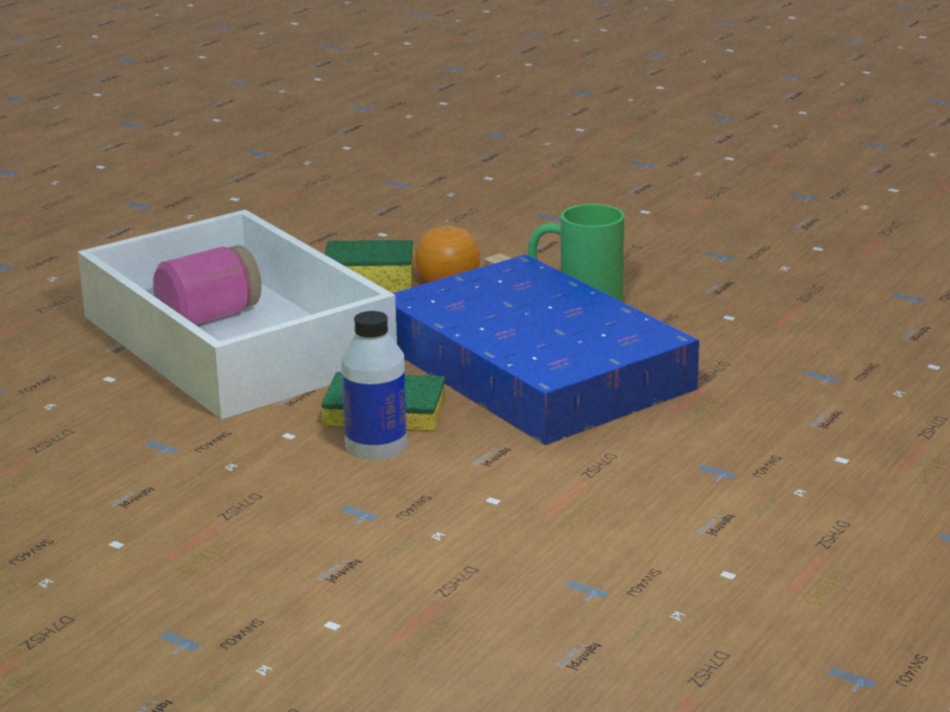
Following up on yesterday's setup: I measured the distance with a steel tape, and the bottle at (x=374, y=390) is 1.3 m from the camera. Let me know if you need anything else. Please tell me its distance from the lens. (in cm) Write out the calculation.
Distance from the camera = 130.0 cm, as given
So the depth is 130.0 cm.
